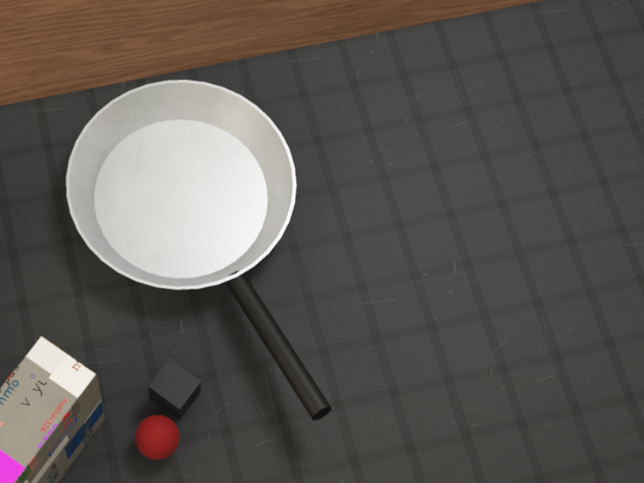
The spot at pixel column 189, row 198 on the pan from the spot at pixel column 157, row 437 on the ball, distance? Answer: I'd say 0.27 m.
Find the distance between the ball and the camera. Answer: It's roughly 1.22 m from the lens.
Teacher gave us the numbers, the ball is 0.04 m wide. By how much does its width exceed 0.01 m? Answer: That would be 0.03 m.
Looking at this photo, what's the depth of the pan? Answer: That's 1.32 m.
